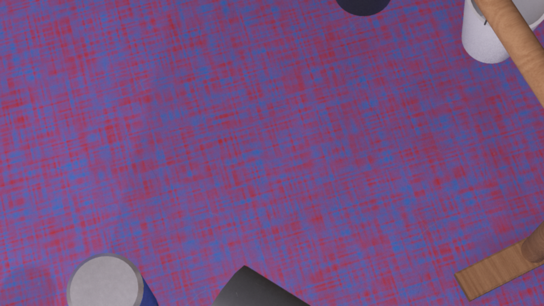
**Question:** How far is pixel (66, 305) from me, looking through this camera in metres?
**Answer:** 0.913 m.

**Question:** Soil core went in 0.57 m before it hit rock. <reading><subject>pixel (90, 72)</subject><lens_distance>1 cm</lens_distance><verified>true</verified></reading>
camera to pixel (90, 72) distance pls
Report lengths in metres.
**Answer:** I think there's been a mix-up: it looks like 1.002 m, not 1 cm.

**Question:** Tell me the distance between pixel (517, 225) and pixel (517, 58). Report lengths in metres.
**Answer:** 0.253 m.

